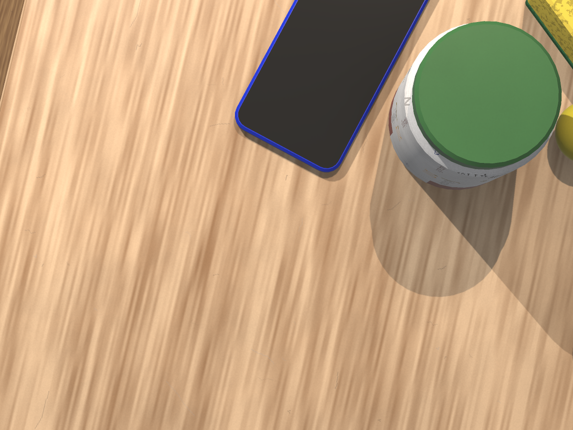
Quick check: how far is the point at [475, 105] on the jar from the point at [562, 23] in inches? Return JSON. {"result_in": 4.7}
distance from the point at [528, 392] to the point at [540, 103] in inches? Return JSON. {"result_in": 7.7}
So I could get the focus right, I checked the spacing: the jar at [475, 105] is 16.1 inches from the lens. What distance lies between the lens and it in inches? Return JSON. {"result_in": 16.1}
